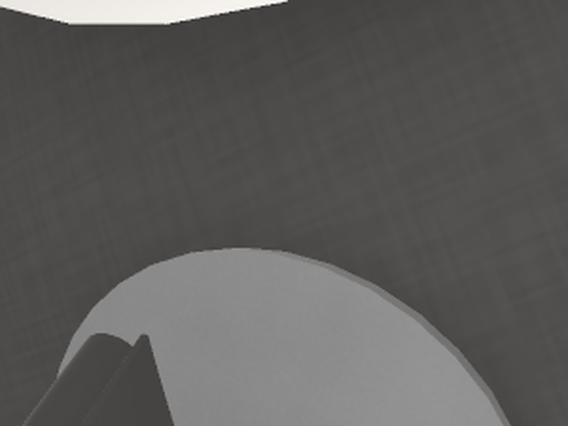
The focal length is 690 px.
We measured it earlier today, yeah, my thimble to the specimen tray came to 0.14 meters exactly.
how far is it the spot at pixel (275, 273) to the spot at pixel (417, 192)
Roughly 0.026 meters

